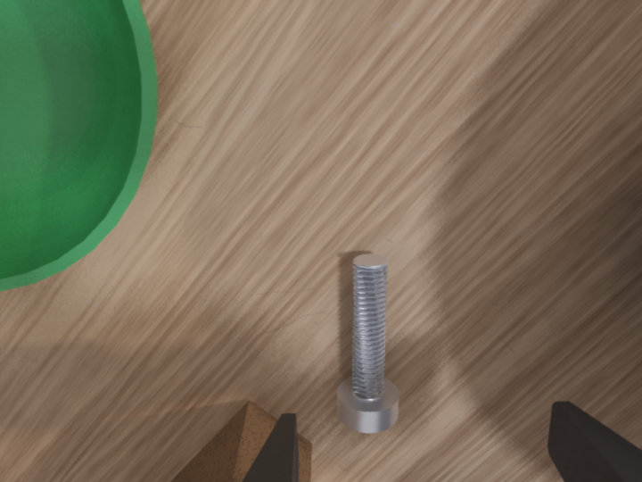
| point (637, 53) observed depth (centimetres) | 13 |
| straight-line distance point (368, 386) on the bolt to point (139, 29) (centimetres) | 11 |
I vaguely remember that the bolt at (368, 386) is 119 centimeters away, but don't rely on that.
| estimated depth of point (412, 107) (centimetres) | 14 |
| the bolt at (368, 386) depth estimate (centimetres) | 15 |
